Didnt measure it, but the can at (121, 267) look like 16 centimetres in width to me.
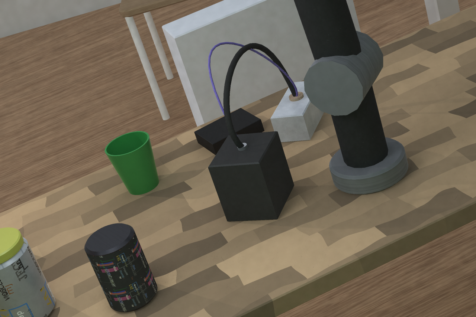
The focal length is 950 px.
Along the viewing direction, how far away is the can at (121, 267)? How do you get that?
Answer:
Physical span ≈ 7.3 cm
Edge pixels: (97, 278), (145, 257)
Span in pixels = sqrt((145 - 97)^2 + (278 - 257)^2) = 52 px
Depth = focal length * physical span / span in pixels = 950 * 7.3 / 52 = 133.4 cm
